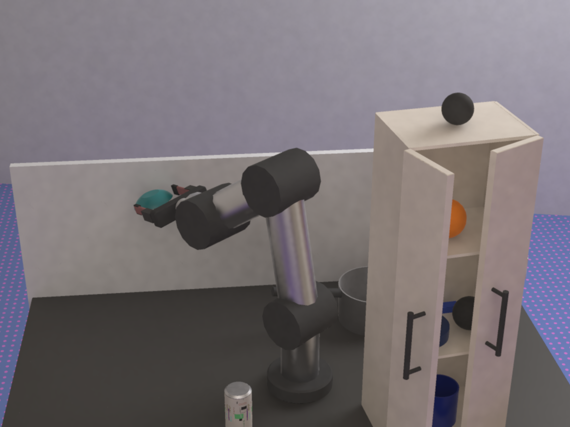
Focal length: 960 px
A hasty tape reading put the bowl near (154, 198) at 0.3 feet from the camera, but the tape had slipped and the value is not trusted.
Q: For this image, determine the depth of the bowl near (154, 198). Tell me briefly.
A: 7.3 feet or so.
